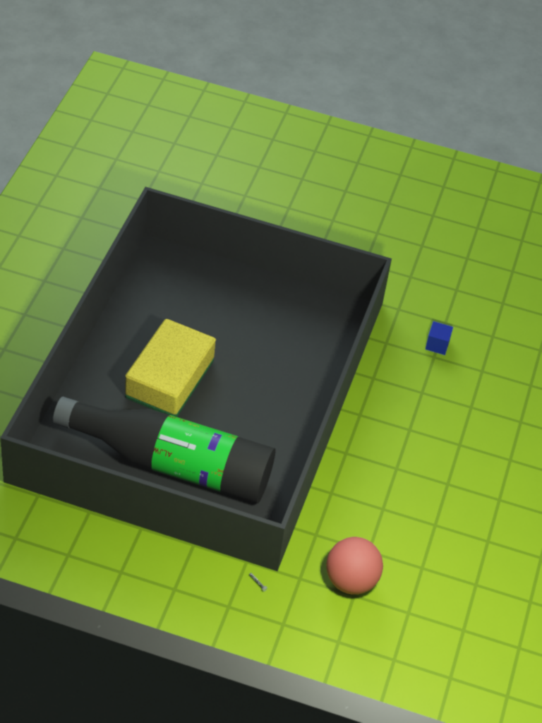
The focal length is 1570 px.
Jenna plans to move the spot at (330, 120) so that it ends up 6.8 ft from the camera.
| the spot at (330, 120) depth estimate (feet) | 6.7 |
